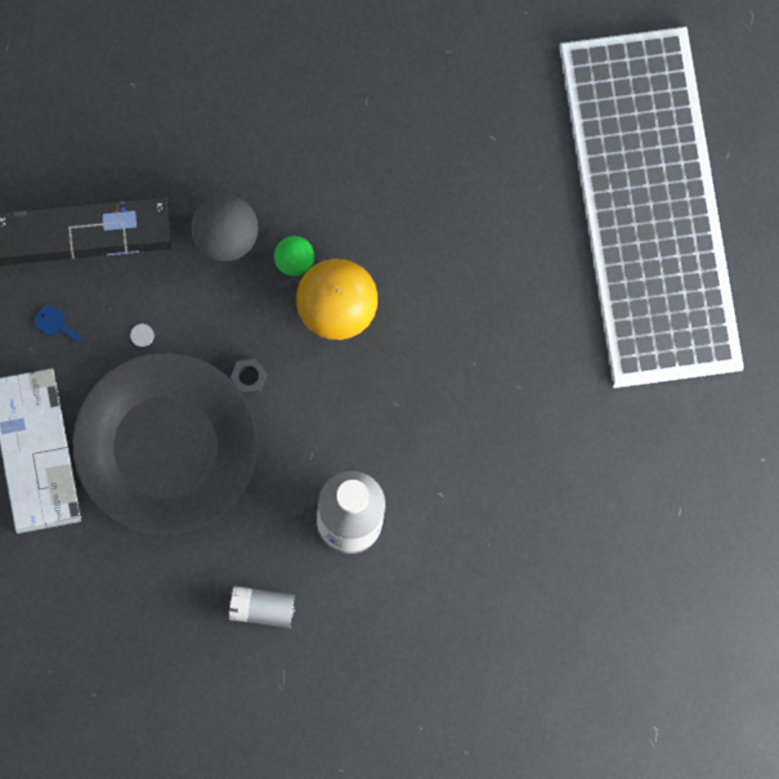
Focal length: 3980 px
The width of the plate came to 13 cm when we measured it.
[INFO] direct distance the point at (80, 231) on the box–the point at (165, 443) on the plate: 16 cm
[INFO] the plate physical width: 13 cm
